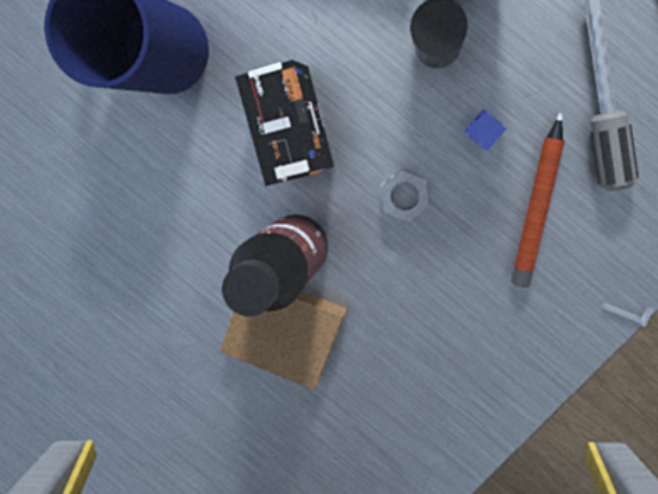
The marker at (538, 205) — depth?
43 centimeters
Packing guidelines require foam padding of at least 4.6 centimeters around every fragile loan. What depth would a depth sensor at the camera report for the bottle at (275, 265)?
36 centimeters
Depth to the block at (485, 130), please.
42 centimeters
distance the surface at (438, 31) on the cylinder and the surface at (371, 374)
26 centimeters
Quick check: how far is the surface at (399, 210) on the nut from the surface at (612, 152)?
15 centimeters
